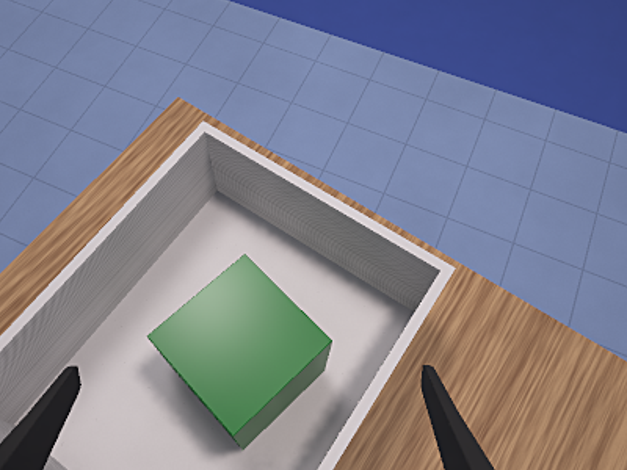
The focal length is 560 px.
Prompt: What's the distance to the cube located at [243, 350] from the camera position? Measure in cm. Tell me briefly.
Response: Seen from the camera, the cube located at [243, 350] lies at a depth of 23.1 centimeters.

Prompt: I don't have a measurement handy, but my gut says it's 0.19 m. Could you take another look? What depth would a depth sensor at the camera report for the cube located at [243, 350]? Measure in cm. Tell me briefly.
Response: The camera sees the cube located at [243, 350] at a depth of 23.1 centimeters.

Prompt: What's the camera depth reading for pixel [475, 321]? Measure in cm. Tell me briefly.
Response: The distance from the camera to pixel [475, 321] is 30.4 centimeters.

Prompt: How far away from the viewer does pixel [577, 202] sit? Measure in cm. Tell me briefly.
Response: Seen from the camera, pixel [577, 202] lies at a depth of 34.2 centimeters.

